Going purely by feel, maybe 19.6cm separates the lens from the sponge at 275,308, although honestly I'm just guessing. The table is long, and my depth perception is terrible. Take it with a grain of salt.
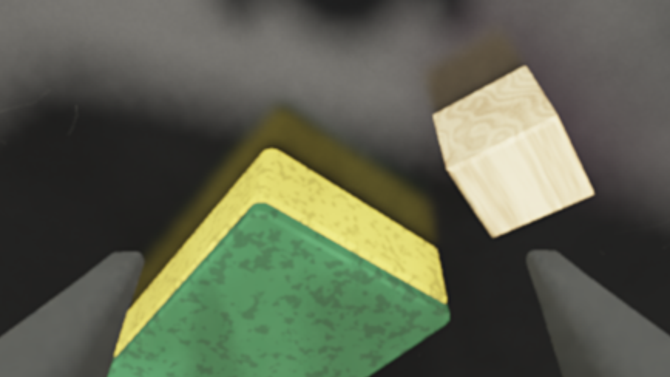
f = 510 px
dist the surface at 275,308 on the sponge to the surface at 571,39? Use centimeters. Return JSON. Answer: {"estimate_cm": 11.6}
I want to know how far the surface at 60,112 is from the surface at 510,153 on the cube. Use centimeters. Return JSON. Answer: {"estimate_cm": 12.9}
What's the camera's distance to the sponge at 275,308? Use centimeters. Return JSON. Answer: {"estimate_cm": 15.9}
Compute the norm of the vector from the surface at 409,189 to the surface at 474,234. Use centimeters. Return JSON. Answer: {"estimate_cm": 3.2}
